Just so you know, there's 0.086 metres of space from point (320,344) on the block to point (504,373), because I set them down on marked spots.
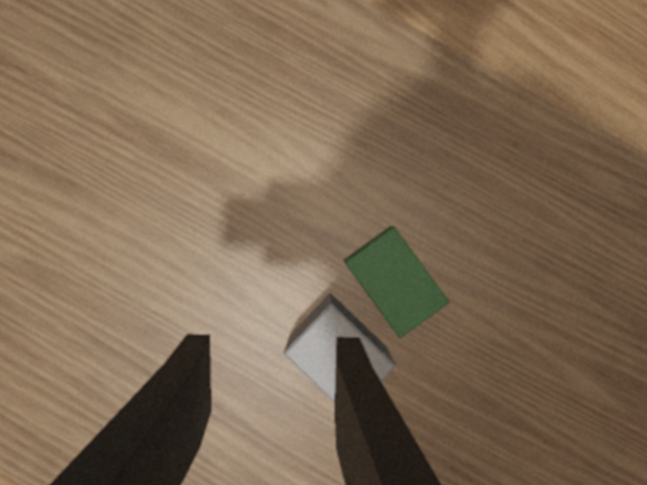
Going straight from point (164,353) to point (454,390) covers 0.122 metres.
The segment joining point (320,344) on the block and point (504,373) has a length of 0.086 metres.
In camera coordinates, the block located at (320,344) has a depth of 0.217 metres.
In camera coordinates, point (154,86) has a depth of 0.249 metres.
